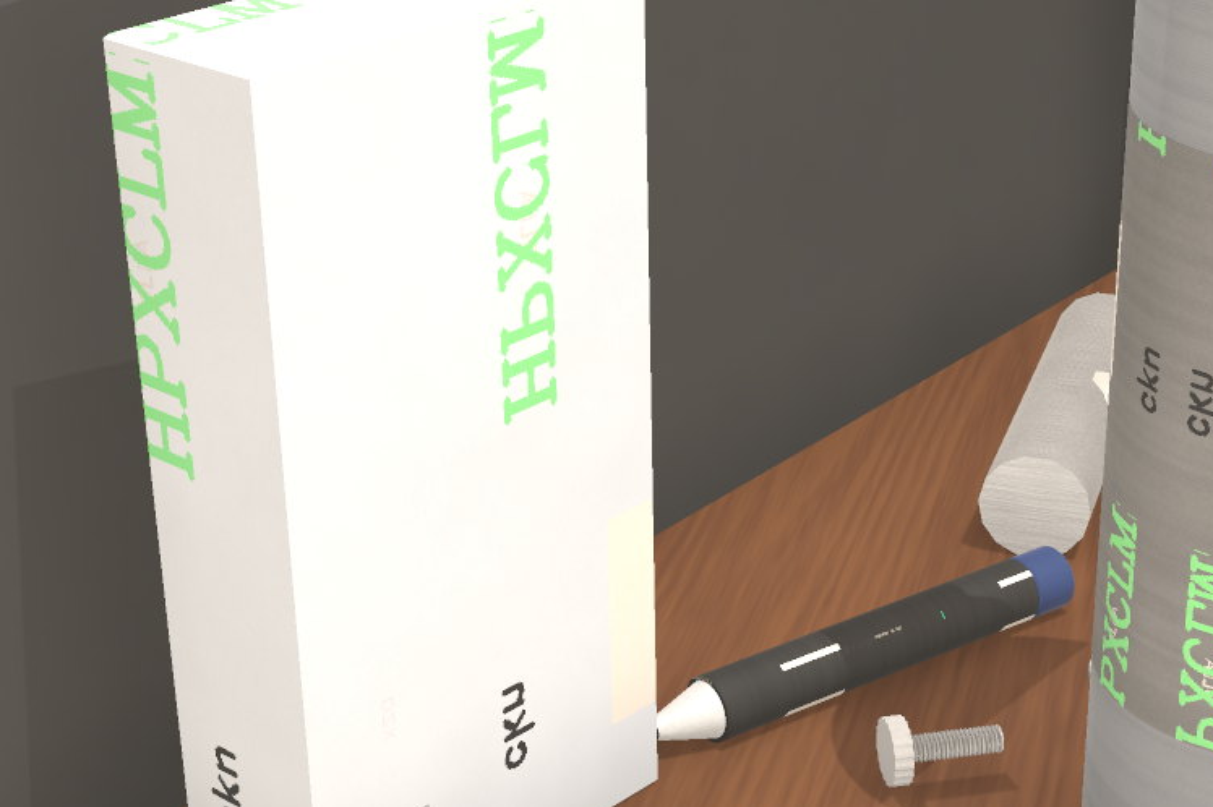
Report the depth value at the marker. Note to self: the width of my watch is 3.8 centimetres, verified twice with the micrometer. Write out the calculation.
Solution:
True size ≈ 1.4 cm
Edge pixels: (851, 619), (874, 680)
Apparent size = √((874 − 851)² + (680 − 619)²) = 65 px
Focal length ≈ 2610 px
Distance from the camera = focal length × true size ÷ apparent size = 2610 × 1.4 ÷ 65 = 56.2 cm
